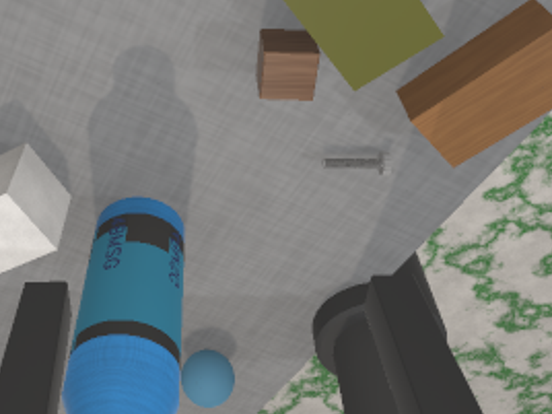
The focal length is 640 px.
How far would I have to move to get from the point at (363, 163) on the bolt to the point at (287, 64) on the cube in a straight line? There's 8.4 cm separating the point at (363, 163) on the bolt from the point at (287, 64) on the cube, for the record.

8.4 cm.

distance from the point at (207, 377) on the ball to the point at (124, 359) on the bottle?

About 15.3 cm.

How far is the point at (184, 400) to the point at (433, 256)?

About 99.6 cm.

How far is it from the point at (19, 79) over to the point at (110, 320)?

About 12.7 cm.

